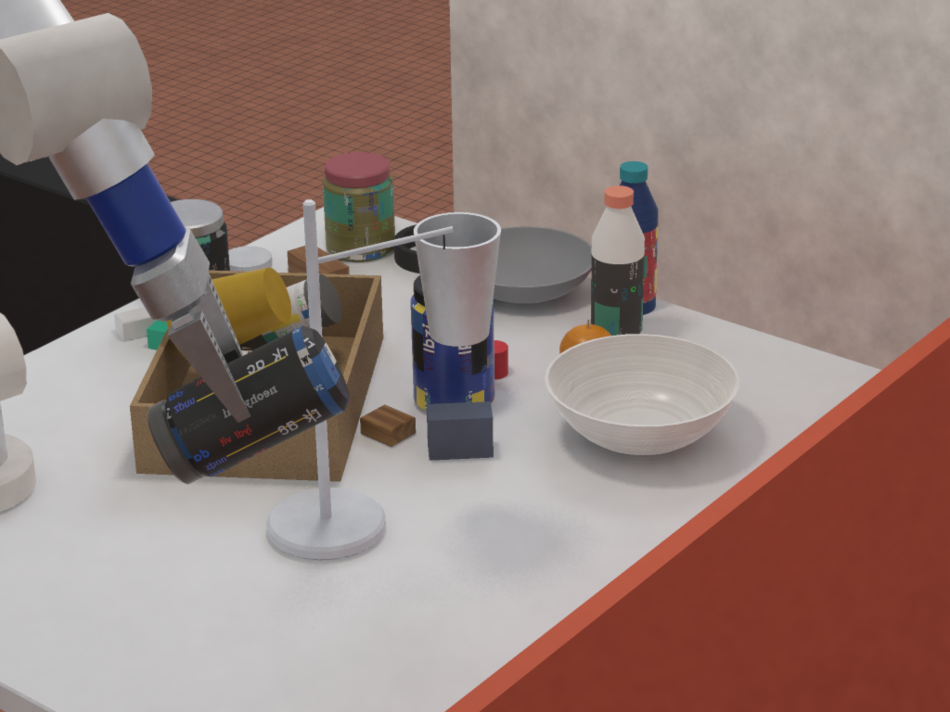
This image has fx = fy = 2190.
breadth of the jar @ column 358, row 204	0.08 meters
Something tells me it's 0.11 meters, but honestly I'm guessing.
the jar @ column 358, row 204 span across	0.08 meters
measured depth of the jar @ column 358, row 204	2.49 meters
